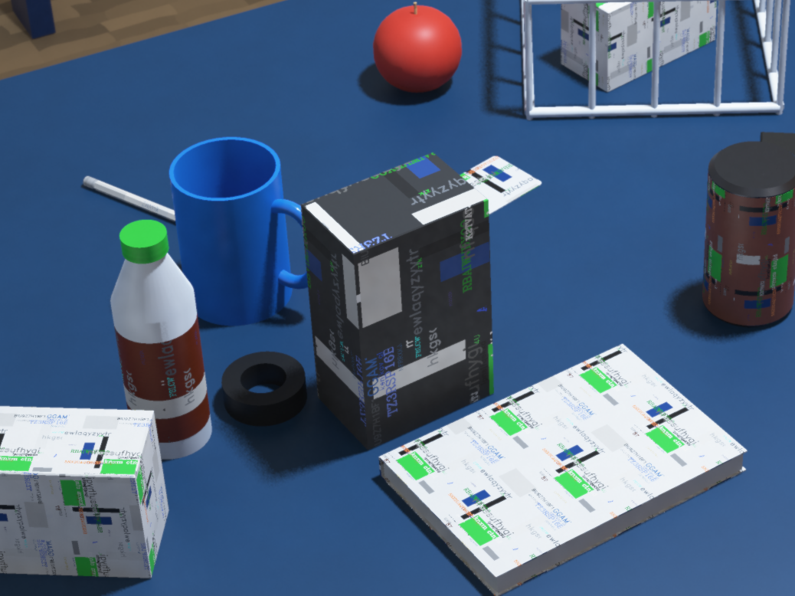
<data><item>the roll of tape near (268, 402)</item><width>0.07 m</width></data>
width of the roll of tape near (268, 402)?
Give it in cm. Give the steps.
Real size = 7.0 cm, as given
There's nothing to calculate: the width is 7.0 cm.
